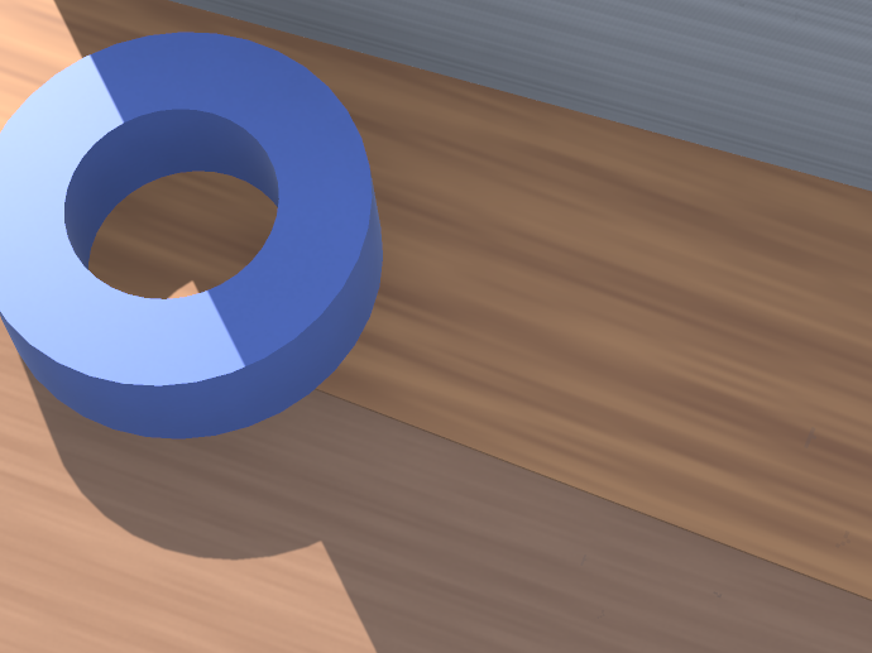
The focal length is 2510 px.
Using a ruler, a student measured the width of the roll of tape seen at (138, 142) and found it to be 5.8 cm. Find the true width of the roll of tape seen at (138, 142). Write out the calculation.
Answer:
Real size: about 5.8 cm, as given
No estimate is needed, so the answer is 5.8 cm.
